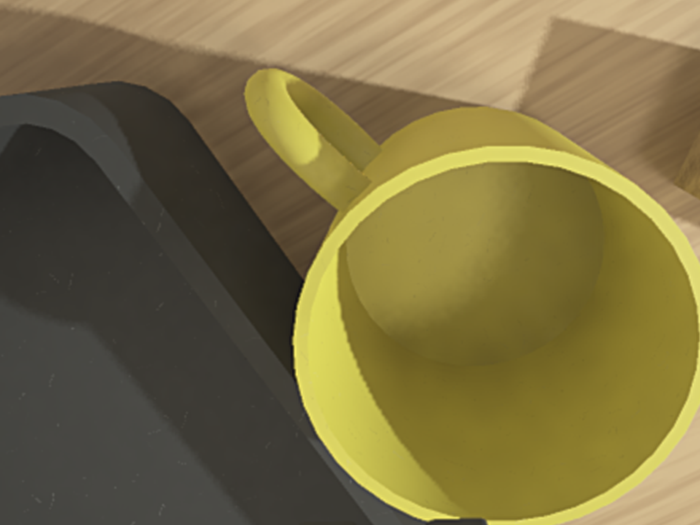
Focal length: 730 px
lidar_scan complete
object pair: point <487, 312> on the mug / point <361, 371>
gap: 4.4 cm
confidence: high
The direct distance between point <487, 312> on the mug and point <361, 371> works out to 4.4 cm.
